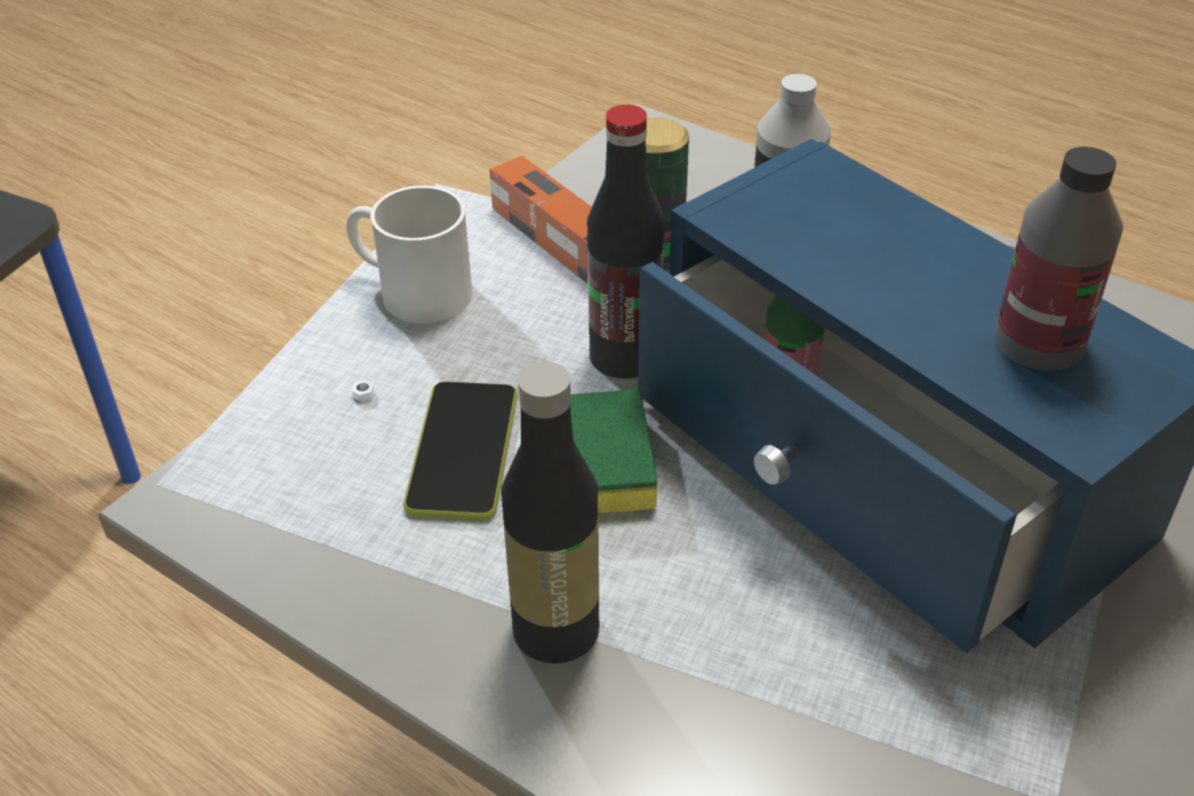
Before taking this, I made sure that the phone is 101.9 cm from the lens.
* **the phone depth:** 101.9 cm
